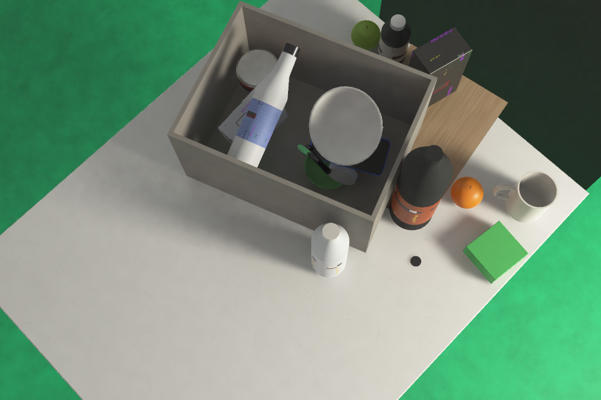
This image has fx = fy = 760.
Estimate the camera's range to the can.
approx. 1.5m

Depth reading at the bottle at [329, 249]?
approx. 1.3m

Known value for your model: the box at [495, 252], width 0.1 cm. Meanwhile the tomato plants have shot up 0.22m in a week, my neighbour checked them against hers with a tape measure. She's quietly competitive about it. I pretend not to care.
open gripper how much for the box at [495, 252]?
I think there's been a mix-up: it looks like 0.1m, not 0.1 cm.

